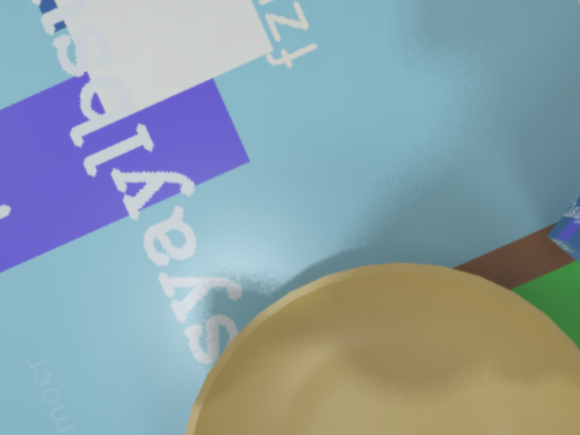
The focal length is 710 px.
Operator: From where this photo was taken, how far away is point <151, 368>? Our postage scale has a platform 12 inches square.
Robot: Maybe 11.3 inches.
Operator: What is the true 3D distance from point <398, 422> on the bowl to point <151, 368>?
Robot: It's about 3.9 inches.
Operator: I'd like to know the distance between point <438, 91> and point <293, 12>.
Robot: The distance is about 2.5 inches.
